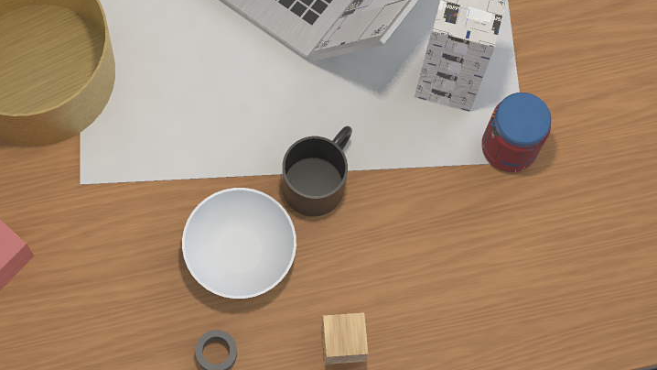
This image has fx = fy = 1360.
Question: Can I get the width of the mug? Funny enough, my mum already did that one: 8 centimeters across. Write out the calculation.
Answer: Physical size ≈ 8.0 cm, as given
No estimate is needed, so the answer is 8.0 cm.
